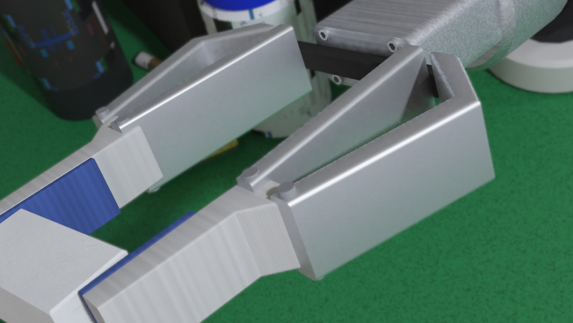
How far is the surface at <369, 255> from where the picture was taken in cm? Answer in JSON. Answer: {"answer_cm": 56.3}
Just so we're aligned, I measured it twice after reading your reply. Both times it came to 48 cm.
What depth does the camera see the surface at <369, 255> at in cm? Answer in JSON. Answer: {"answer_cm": 48}
